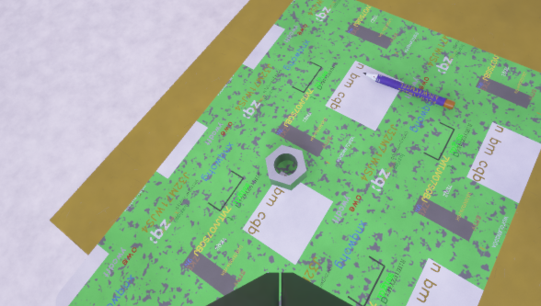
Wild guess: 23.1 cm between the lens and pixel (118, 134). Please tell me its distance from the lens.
134.7 cm
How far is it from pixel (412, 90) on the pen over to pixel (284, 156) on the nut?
16.2 cm
